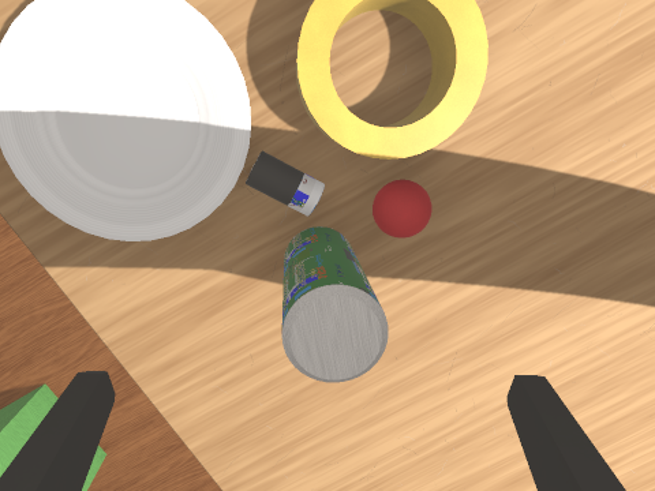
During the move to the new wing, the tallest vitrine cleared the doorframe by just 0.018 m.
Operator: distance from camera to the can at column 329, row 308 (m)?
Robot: 0.22
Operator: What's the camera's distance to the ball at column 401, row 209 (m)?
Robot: 0.307
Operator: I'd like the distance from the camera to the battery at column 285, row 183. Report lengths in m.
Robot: 0.31
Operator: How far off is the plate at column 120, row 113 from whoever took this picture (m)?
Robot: 0.31
